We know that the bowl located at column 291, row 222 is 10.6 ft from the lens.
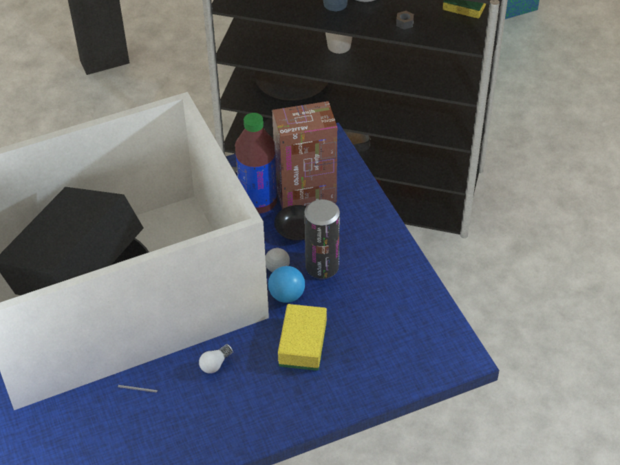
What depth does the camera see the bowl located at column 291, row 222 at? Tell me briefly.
10.6 ft.
